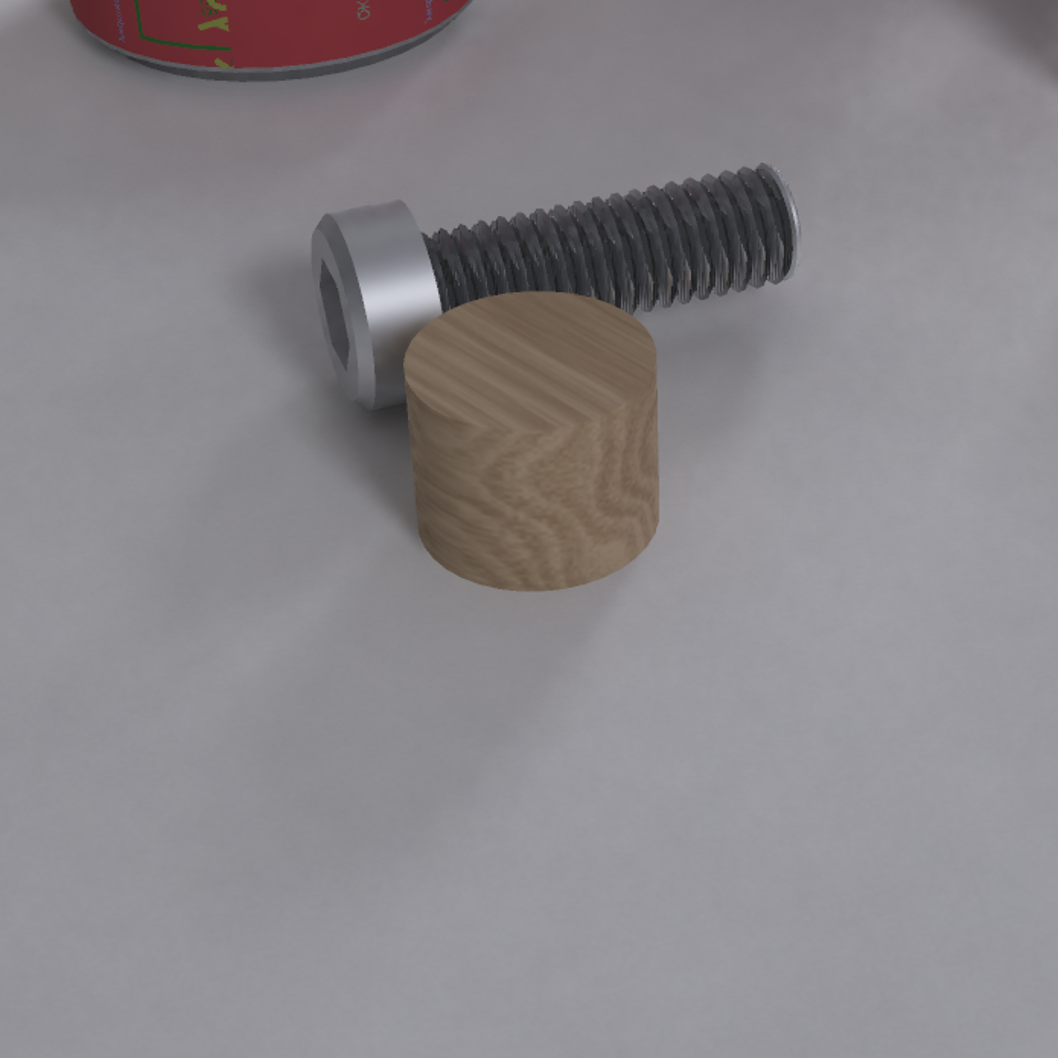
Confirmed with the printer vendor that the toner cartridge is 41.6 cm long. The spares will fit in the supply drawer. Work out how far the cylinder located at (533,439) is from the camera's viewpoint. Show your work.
Real size ~ 3.4 cm
Opposite edges: (411, 452), (656, 430)
Apparent size = sqrt((656 - 411)**2 + (452 - 430)**2) = 246 px
Focal length ~ 2360 px
Depth = focal length * real size / apparent size = 2360 * 3.4 / 246 = 32.6 cm
